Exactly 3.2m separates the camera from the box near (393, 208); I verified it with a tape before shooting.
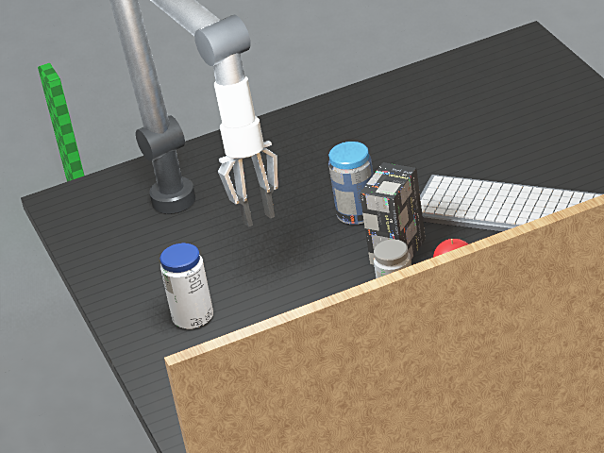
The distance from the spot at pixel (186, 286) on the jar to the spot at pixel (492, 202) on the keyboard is 0.59m.
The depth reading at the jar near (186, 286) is 3.17m.
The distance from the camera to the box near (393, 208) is 3.2m.
